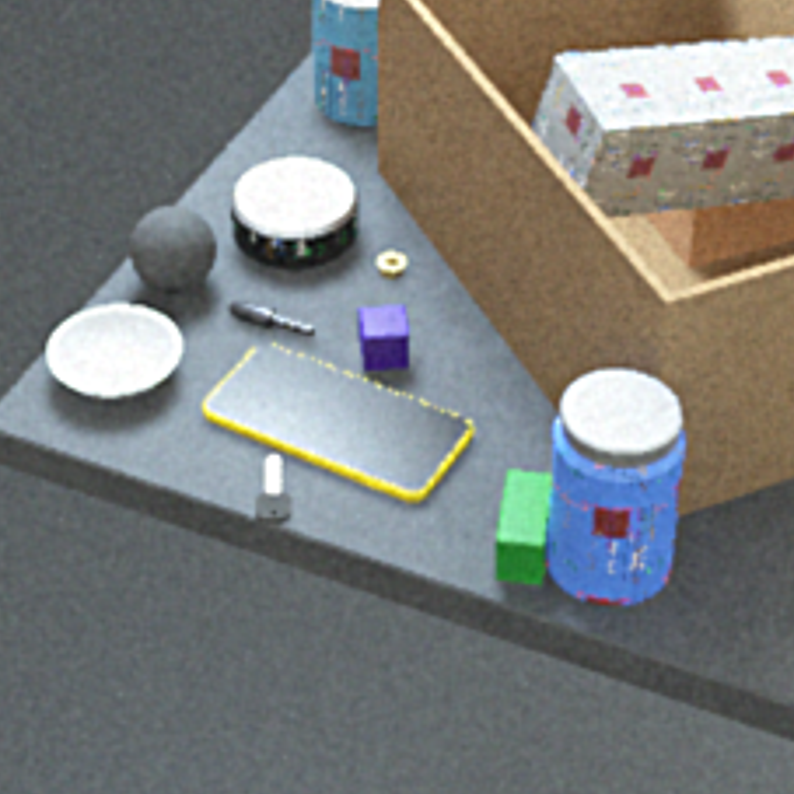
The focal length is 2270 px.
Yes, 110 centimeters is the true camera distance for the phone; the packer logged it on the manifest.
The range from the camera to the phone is 110 centimeters.
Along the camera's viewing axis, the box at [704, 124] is 110 centimeters out.
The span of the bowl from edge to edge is 6 centimeters.
